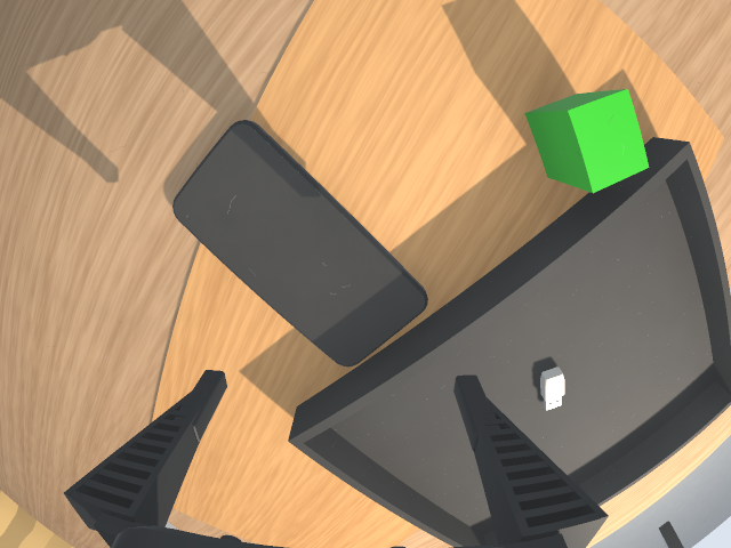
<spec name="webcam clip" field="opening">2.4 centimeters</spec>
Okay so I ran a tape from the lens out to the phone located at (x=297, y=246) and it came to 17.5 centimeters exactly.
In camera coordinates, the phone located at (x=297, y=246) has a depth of 17.5 centimeters.
